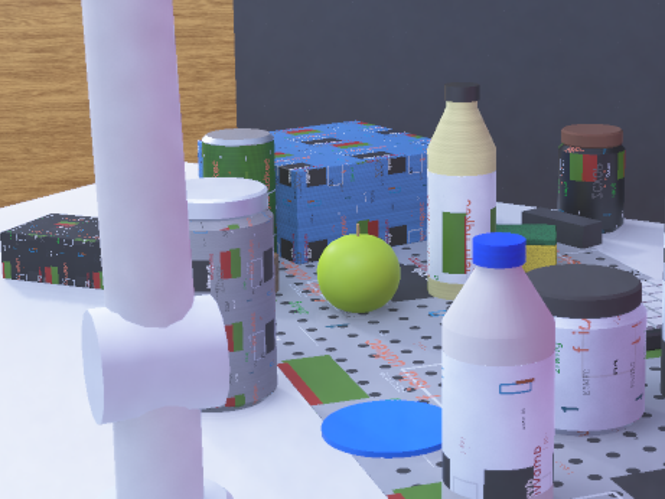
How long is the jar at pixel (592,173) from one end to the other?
roughly 9.4 centimetres
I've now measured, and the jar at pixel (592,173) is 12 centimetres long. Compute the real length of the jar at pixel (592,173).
12 centimetres
